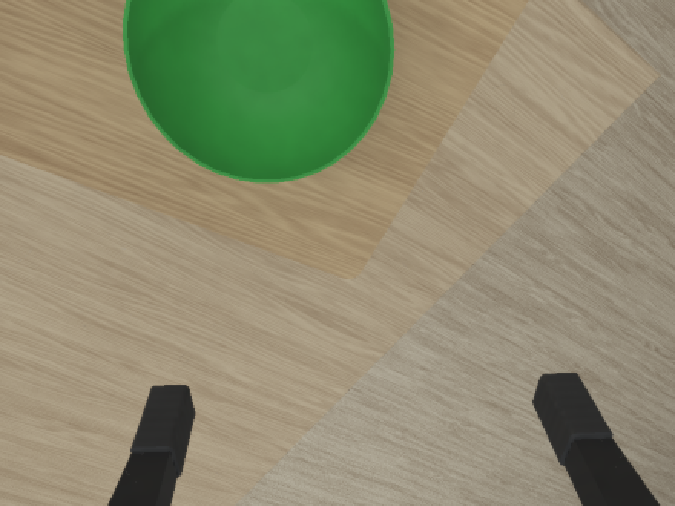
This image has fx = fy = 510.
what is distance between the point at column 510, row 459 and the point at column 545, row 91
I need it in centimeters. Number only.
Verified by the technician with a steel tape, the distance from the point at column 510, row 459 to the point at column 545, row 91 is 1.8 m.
180
